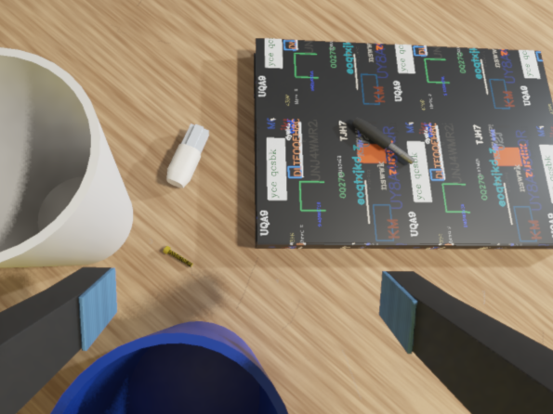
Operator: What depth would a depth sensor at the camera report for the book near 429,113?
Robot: 25 cm.
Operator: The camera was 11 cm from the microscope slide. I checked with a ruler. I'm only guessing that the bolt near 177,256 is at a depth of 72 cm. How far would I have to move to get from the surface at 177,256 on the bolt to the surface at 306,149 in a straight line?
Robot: 10 cm.
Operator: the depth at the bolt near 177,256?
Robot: 22 cm.
